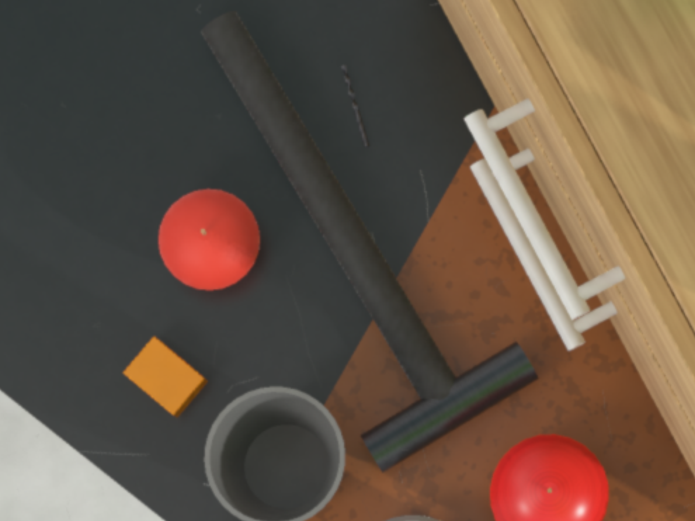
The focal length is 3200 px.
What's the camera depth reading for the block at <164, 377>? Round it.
6 ft
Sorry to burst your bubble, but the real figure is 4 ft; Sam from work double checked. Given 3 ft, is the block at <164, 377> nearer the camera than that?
nope
